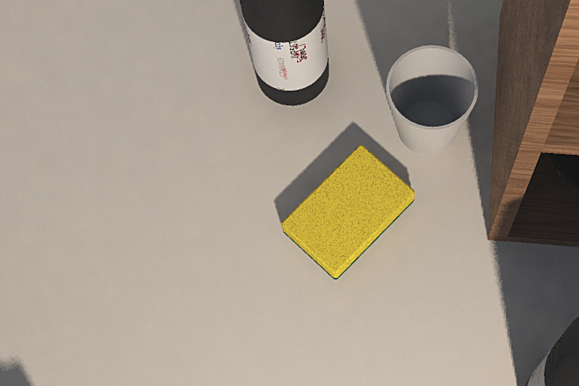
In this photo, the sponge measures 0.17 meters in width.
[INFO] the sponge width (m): 0.17
